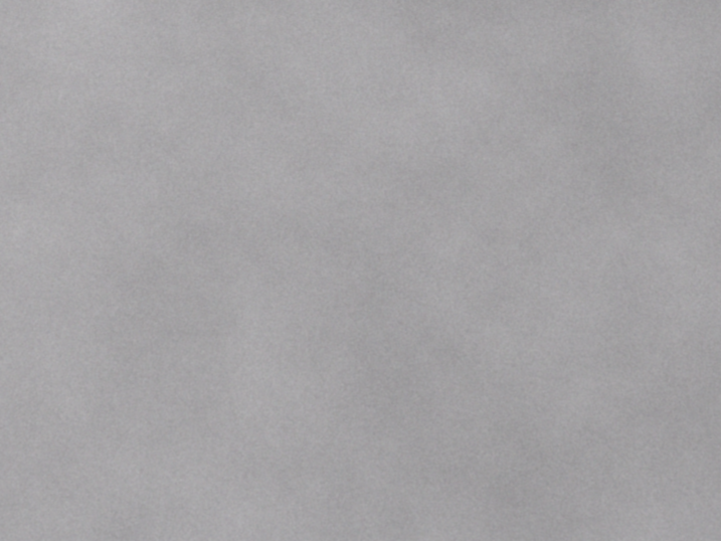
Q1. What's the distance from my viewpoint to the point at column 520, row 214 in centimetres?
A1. About 49.7cm from the camera.

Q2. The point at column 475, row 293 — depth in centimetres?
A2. 48.4cm or so.

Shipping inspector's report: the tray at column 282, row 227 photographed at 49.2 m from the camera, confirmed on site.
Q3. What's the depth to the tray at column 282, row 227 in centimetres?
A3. I think there's been a mix-up: it looks like 49.2cm, not 49.2 m.

